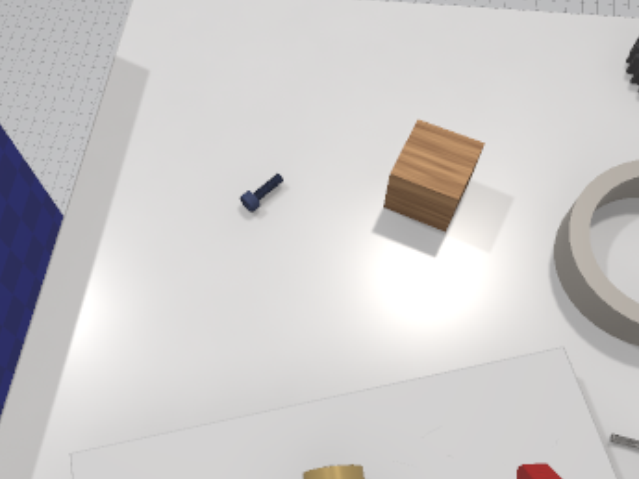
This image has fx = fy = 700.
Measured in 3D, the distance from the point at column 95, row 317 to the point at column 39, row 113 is 1.29 m.
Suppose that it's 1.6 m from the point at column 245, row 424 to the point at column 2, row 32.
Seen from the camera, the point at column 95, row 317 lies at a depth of 0.373 m.
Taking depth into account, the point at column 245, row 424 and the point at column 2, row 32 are 1.6 m apart.
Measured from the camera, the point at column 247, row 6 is 0.469 m away.
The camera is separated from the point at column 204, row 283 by 0.383 m.
